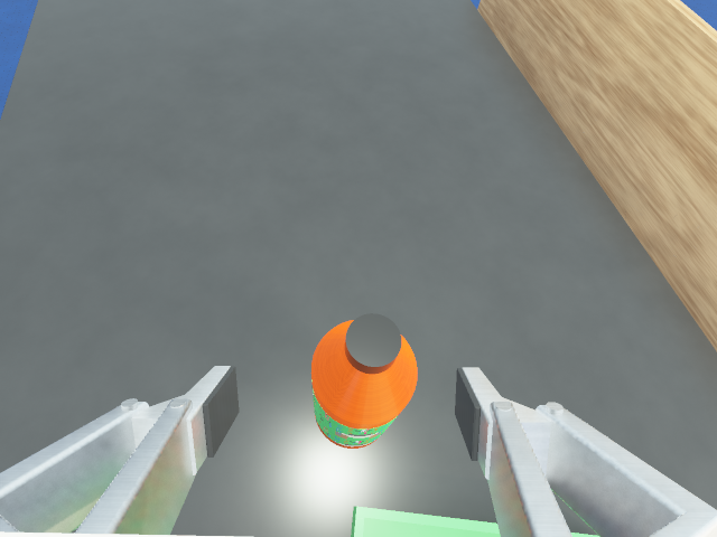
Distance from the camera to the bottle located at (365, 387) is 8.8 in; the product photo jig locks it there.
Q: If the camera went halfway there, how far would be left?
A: 4.4 in
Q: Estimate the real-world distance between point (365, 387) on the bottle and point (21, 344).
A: 13.4 in
